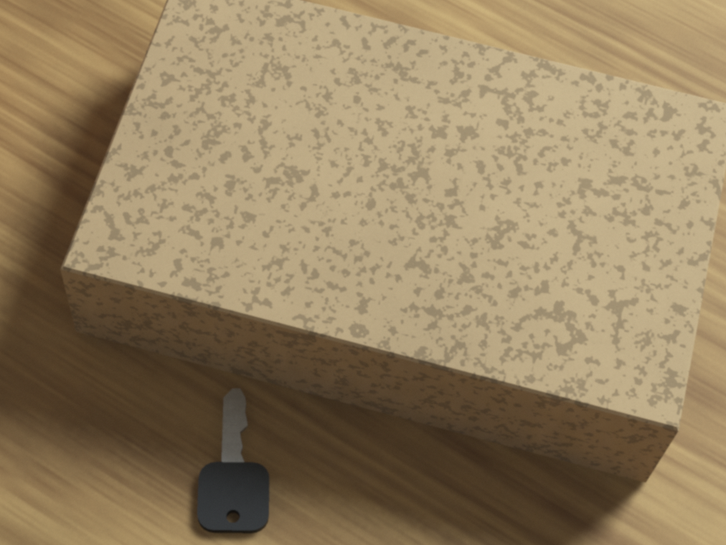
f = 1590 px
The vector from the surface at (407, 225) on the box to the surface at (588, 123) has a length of 0.067 meters.
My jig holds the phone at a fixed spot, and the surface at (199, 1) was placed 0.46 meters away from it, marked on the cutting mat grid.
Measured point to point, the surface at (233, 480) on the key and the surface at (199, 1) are 0.138 meters apart.
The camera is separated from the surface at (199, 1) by 0.46 meters.
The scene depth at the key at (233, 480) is 0.434 meters.
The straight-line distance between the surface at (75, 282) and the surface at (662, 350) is 0.156 meters.
